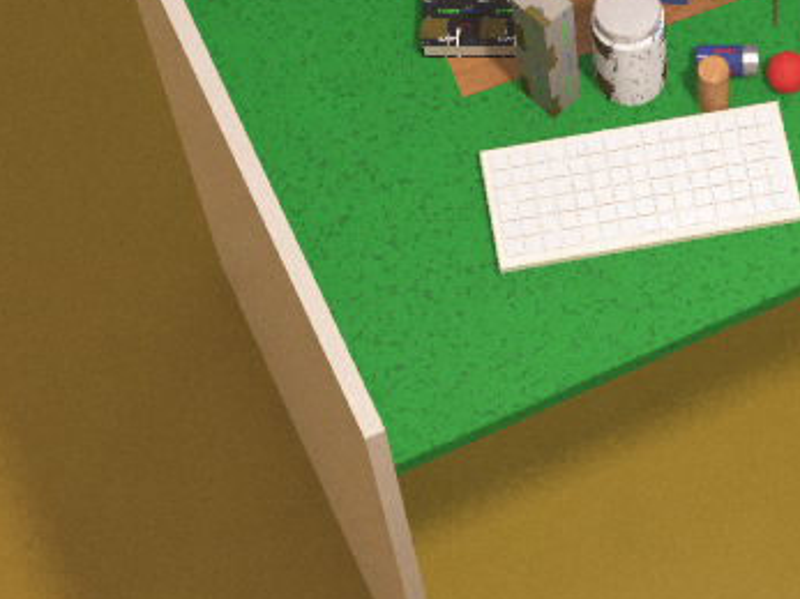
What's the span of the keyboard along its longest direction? Approximately 0.3 meters.
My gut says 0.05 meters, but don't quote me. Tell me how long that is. Approximately 0.3 meters.
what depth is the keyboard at Approximately 3.16 meters.
